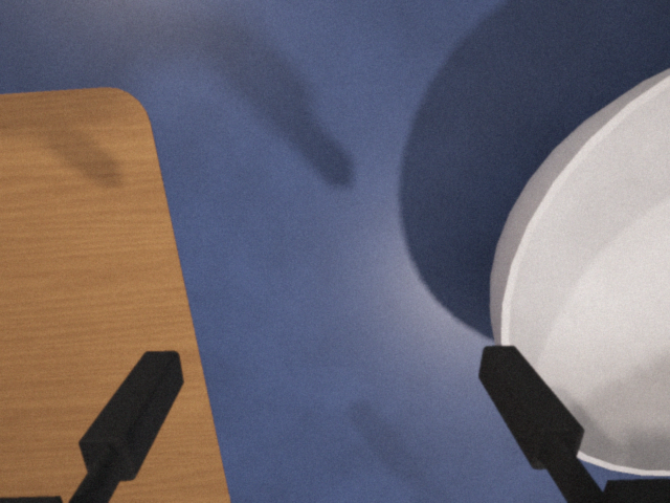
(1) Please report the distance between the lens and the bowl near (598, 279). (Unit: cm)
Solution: 20.7 cm
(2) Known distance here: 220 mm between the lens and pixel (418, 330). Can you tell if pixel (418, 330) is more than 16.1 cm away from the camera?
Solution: yes
